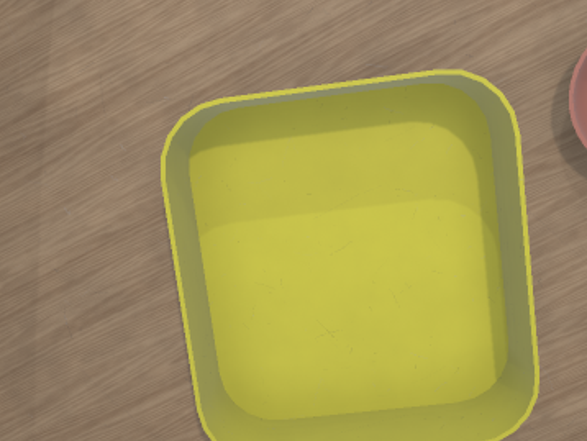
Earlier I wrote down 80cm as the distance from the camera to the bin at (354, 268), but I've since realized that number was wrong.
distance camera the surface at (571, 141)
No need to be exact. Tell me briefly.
The surface at (571, 141) is at a depth of 45cm.

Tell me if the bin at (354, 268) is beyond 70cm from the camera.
no

